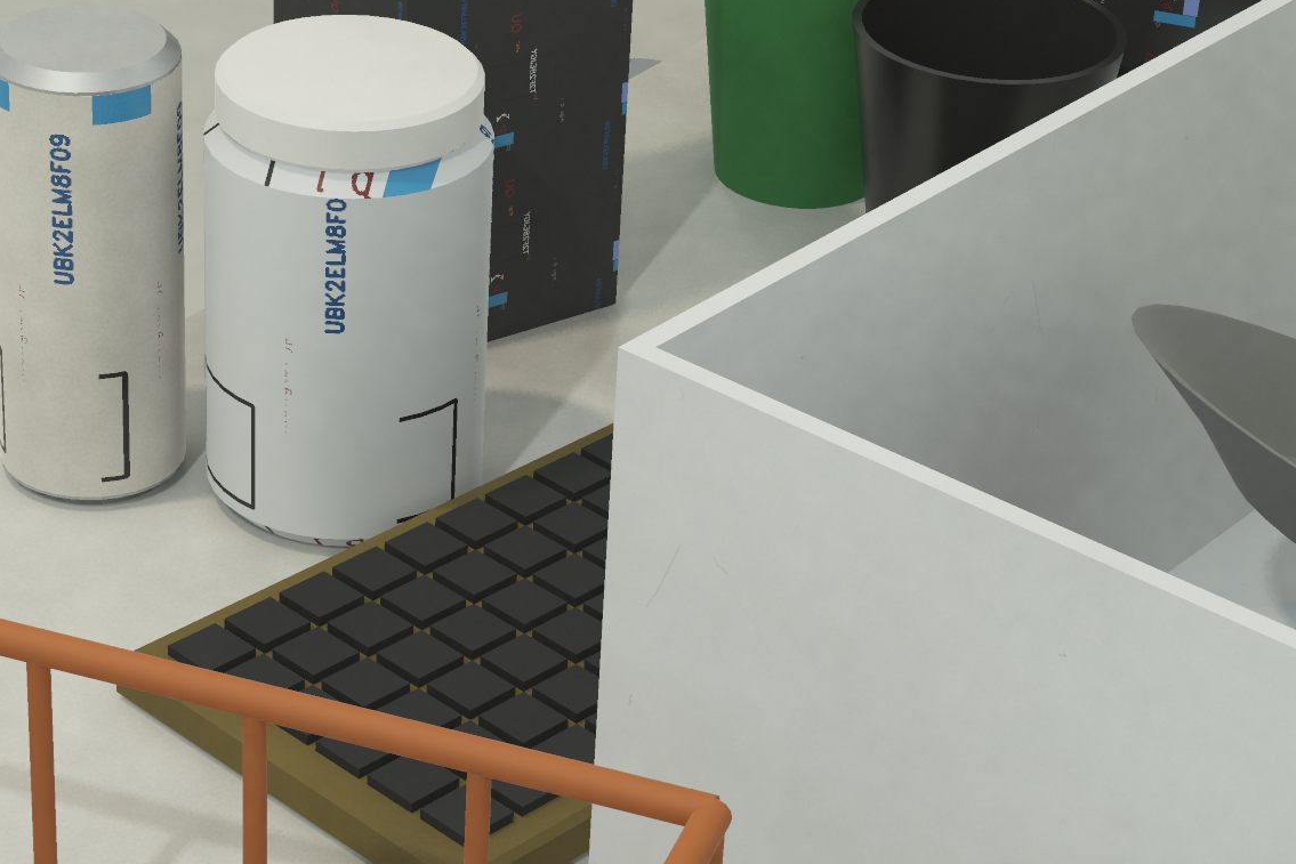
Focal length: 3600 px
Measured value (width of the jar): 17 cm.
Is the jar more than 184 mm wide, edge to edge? no
